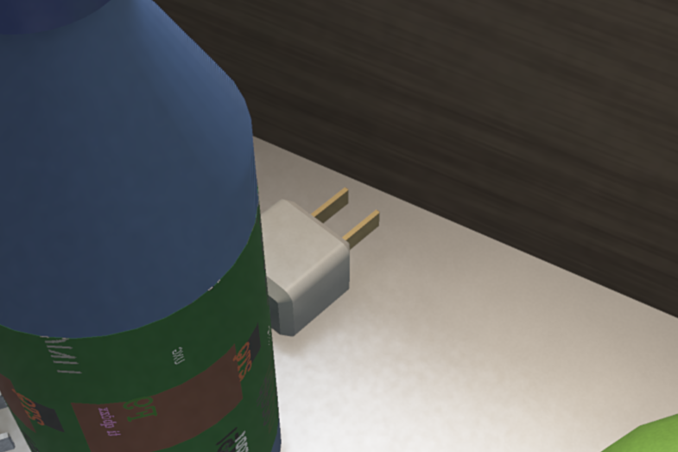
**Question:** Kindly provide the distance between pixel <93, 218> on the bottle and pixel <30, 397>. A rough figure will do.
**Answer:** It's about 2 in.

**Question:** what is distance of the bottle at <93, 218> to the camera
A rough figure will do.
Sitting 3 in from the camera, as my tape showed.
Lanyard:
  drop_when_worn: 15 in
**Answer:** According to the information above, 3 in.

